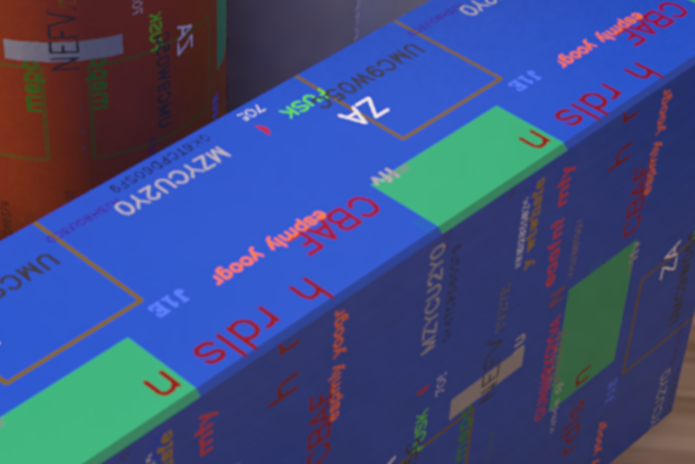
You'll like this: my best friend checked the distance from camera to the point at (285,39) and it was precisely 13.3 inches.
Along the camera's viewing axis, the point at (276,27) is 13.3 inches out.
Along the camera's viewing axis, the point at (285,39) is 13.3 inches out.
